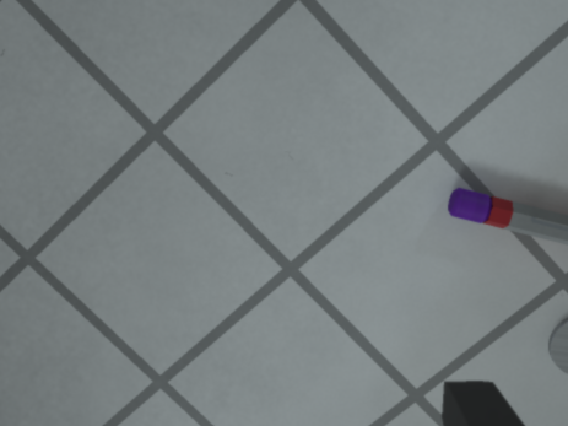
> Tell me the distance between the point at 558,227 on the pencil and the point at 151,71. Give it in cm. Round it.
Close to 12cm.
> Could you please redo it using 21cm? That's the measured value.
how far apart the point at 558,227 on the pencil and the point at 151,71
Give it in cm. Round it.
That's given as 21cm.
